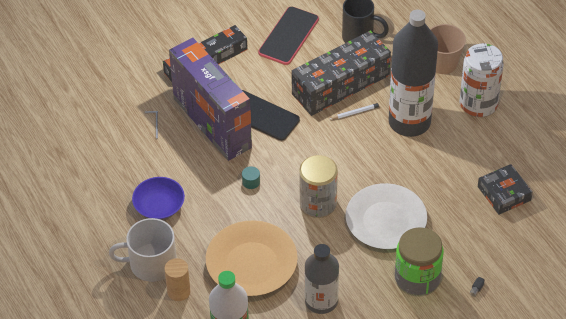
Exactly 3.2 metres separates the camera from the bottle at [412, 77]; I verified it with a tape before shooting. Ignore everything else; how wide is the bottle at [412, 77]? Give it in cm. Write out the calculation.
Distance ~ 320.0 cm (given)
Edge pixels: (391, 71), (435, 74)
Size in the image = sqrt((435 - 391)**2 + (74 - 71)**2) = 44 px
Focal length ~ 1620 px
Real size = distance * size in the image / focal length = 320.0 * 44 / 1620 = 8.7 cm
